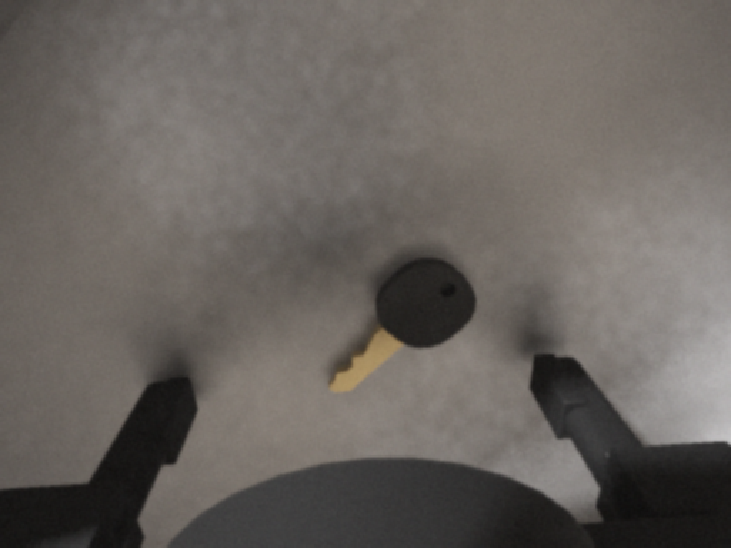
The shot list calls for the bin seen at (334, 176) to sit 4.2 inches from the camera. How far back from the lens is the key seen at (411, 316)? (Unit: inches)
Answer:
Somewhere near 4.3 inches.
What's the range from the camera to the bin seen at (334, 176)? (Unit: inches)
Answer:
3.7 inches.
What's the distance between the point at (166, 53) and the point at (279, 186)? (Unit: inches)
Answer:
Approximately 1.2 inches.
